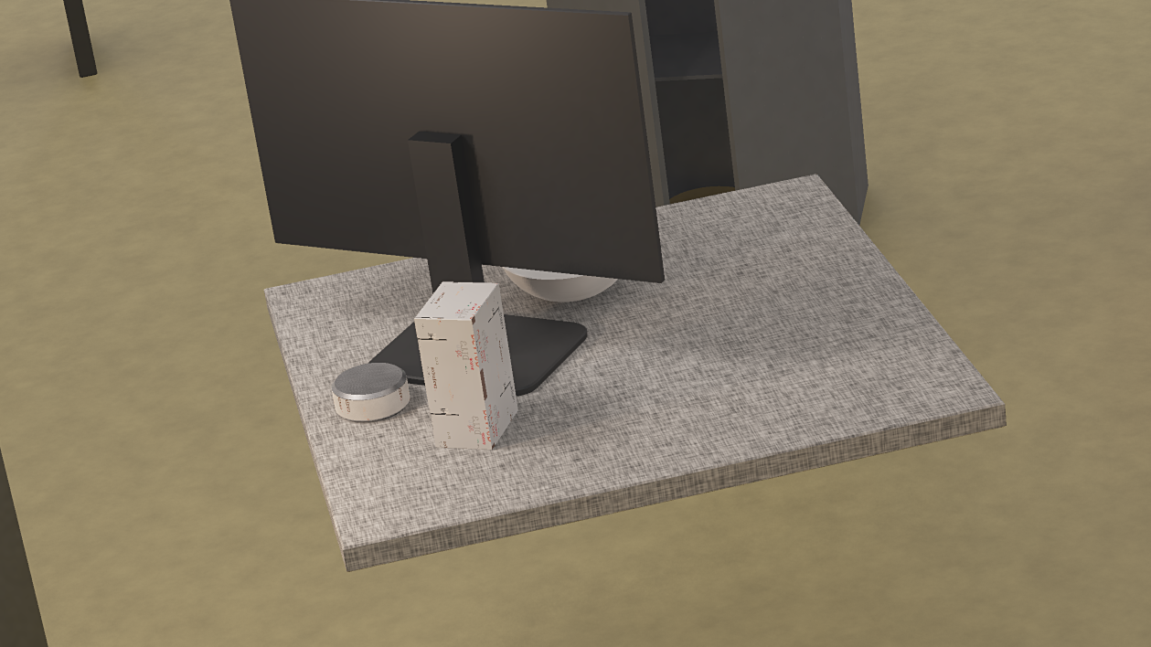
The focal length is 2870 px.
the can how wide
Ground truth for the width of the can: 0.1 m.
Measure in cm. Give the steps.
Physical size = 10.0 cm, as given
No estimate is needed, so the answer is 10.0 cm.
